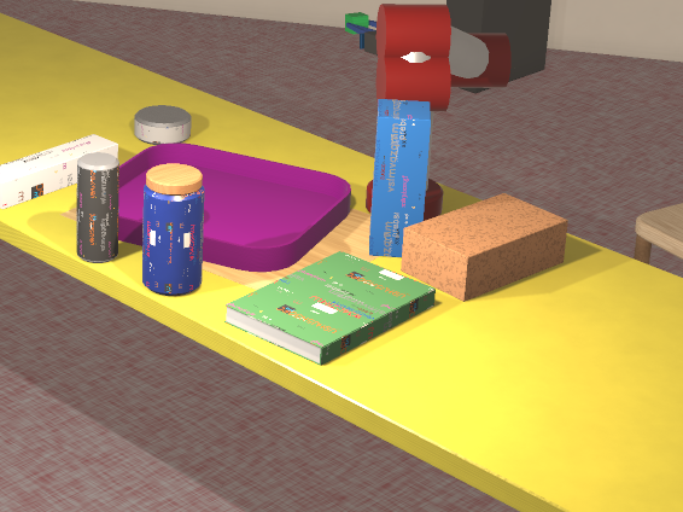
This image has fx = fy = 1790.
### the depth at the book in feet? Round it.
7 feet.

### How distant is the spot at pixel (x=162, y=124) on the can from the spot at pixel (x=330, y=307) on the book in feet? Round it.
2 feet.

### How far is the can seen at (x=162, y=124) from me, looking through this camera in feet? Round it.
9 feet.

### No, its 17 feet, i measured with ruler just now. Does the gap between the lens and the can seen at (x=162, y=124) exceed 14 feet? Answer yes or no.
Yes.

